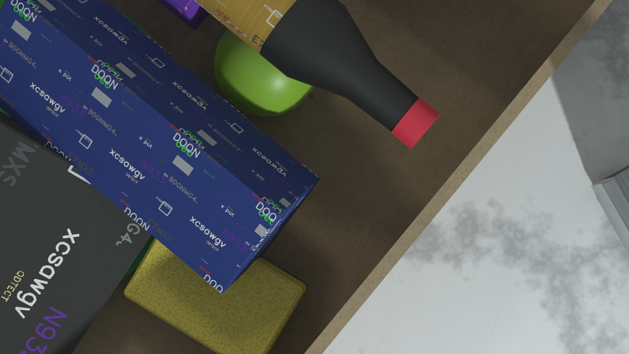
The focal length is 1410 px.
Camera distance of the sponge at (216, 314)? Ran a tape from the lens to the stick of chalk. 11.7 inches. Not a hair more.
38 inches
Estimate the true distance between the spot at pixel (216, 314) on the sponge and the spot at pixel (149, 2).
9.4 inches
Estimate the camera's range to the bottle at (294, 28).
35.2 inches
